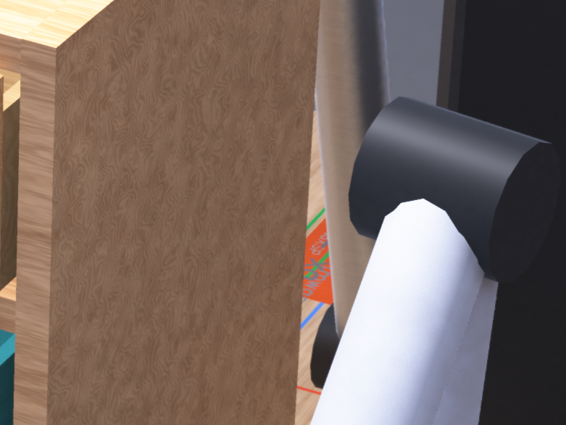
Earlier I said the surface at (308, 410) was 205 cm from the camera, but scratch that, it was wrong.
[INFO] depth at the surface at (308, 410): 259 cm
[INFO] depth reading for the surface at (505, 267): 176 cm
